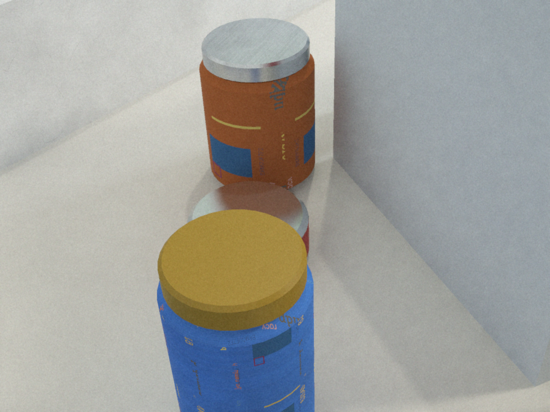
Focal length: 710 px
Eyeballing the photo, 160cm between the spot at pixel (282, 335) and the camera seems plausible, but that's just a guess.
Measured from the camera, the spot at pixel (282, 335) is 30.4cm away.
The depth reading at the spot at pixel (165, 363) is 44.1cm.
